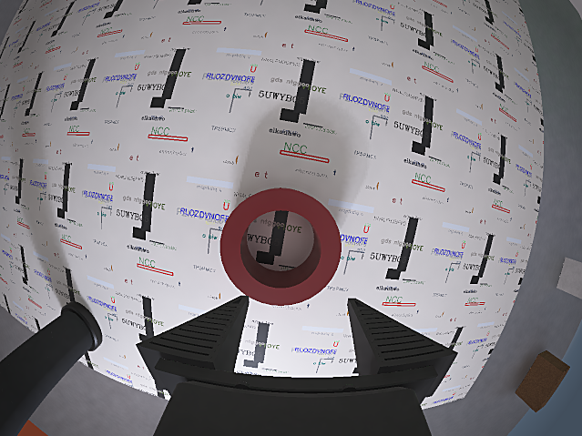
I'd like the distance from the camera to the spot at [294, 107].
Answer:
About 250 millimetres from the camera.
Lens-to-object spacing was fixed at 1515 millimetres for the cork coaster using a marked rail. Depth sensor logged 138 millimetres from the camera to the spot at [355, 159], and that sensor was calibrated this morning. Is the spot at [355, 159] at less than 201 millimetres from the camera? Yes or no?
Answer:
yes
